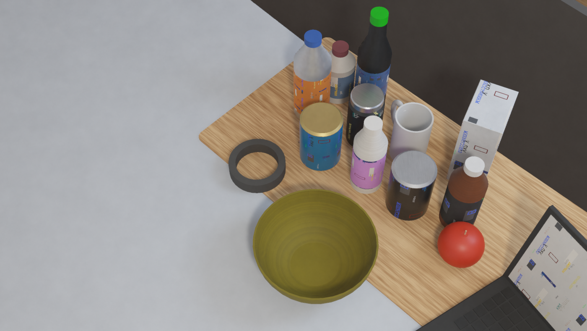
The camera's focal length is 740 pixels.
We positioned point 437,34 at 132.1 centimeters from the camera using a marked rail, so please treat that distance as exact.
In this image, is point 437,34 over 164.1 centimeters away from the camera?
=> no
